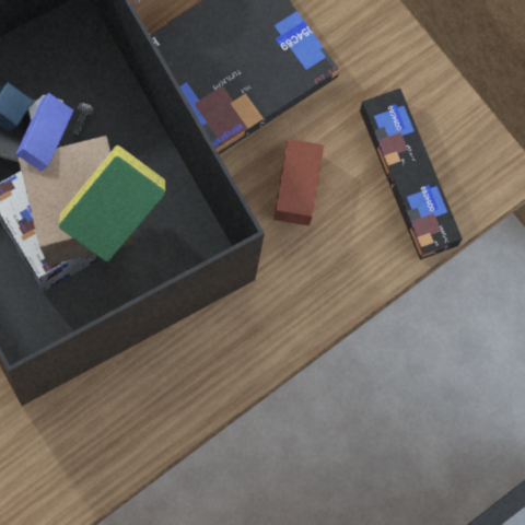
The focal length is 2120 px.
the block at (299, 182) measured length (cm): 9
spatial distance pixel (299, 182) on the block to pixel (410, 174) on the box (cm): 13
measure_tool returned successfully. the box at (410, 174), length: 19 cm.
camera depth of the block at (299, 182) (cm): 235
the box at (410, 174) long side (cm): 19
